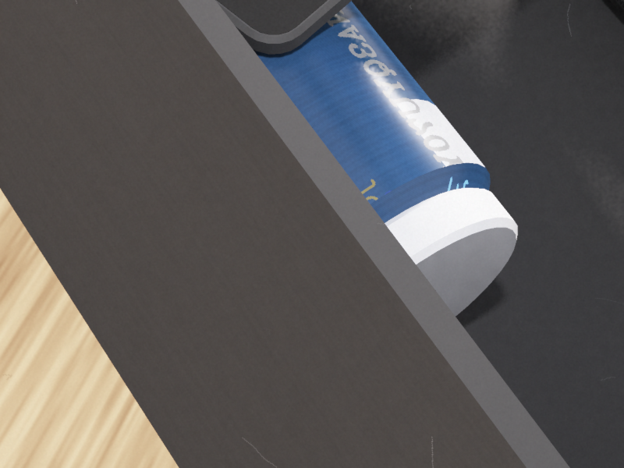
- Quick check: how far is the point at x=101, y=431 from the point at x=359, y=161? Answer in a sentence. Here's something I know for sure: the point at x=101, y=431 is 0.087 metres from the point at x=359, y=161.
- The stated value is 0.087 metres.
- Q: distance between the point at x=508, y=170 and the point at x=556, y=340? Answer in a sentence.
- It comes to 0.062 metres.
